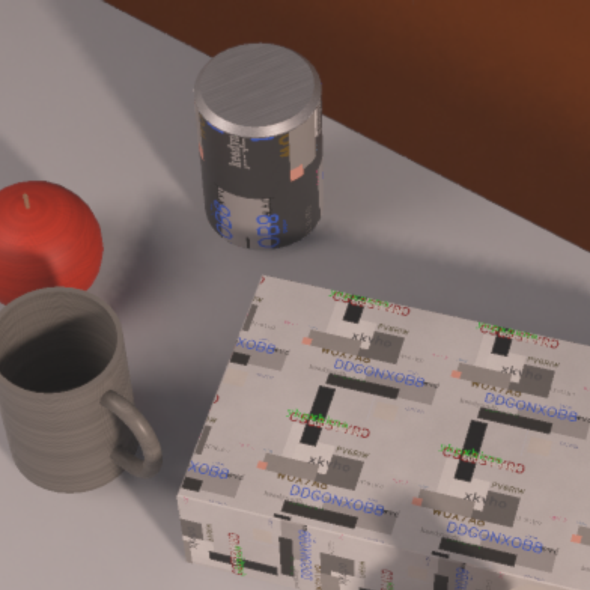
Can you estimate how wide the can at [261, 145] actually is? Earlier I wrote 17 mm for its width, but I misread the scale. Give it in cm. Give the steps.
Depth ~ 116.4 cm
Endpoints: (198, 148), (320, 145)
Size in the image = sqrt((320 - 198)**2 + (148 - 145)**2) = 122 px
Focal length ~ 1990 px
True size = depth * size in the image / focal length = 116.4 * 122 / 1990 = 7.1 cm
